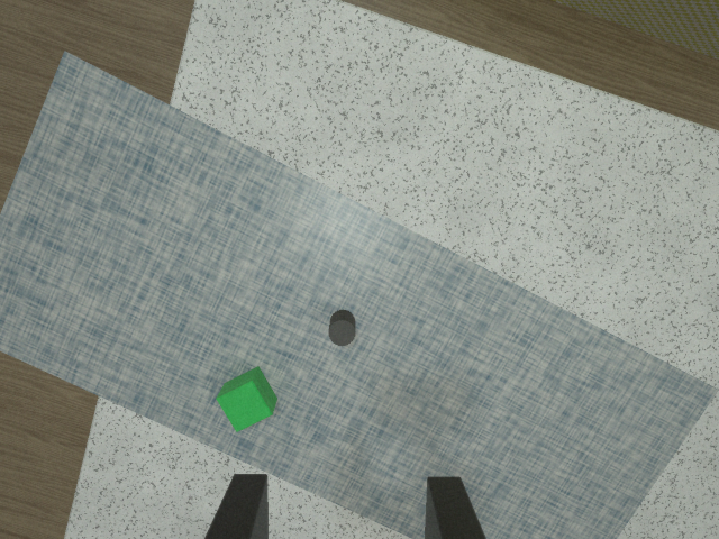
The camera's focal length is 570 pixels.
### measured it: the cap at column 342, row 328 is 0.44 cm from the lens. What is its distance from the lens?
0.44 cm can't be right. It looks like about 0.44 m.

